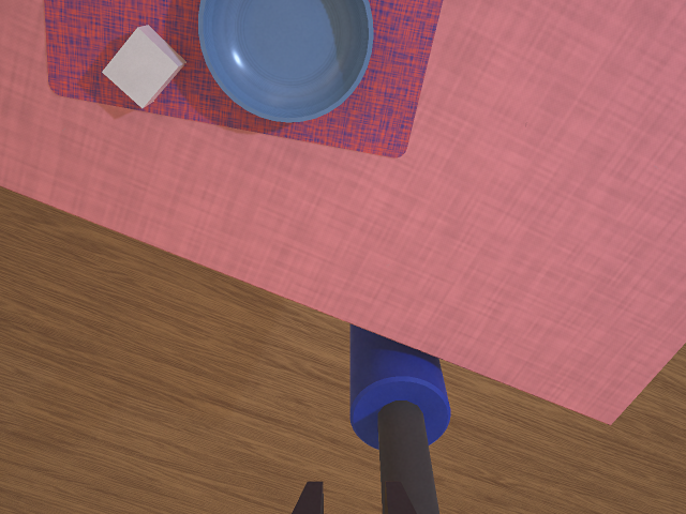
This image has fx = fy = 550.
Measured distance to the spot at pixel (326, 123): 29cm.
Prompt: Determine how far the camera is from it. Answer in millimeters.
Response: 290

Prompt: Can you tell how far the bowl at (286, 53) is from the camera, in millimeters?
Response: 272

